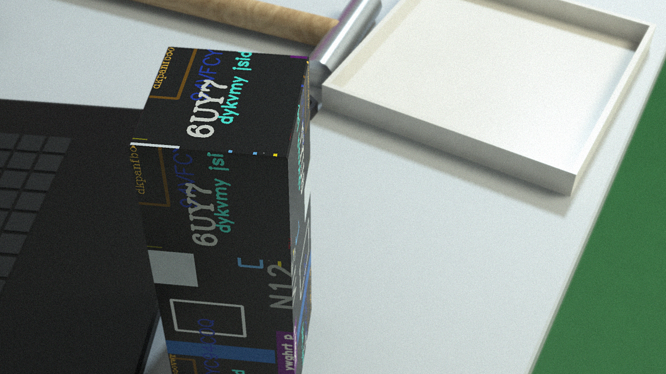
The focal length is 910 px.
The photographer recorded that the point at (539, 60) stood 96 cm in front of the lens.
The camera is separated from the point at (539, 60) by 96 cm.
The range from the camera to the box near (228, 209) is 51.8 cm.
